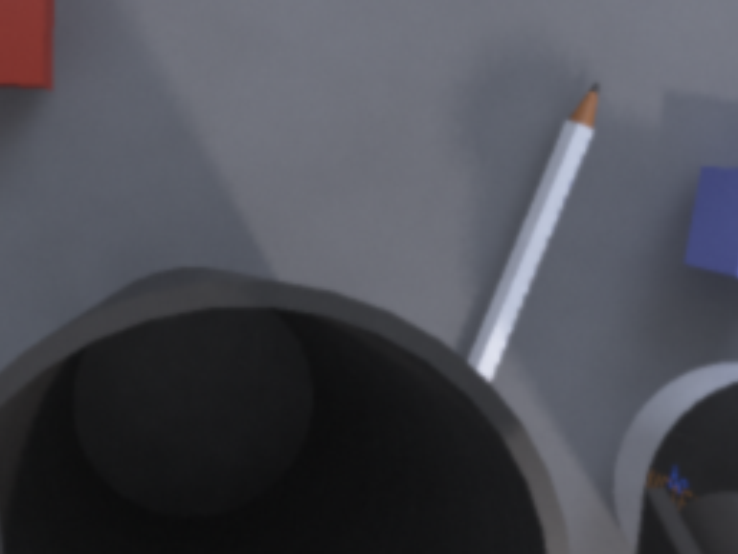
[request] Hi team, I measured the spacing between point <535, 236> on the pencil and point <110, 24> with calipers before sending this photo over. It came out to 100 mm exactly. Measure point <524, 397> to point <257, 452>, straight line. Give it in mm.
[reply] ~62 mm
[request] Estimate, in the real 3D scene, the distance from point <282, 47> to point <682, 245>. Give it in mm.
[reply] ~101 mm
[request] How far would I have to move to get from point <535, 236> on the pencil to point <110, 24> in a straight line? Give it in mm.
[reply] 100 mm
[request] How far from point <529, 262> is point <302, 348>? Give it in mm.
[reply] ~52 mm
